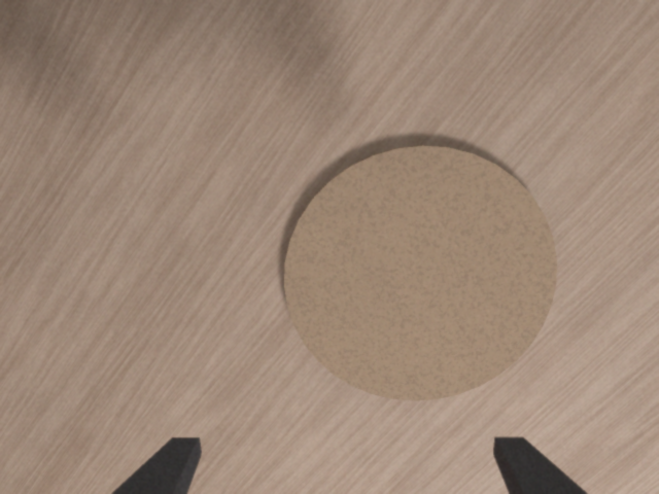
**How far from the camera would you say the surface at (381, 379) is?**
0.18 m

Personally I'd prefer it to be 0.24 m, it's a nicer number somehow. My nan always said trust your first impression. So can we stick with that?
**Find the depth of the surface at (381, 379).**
0.18 m

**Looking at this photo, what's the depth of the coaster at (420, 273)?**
0.17 m

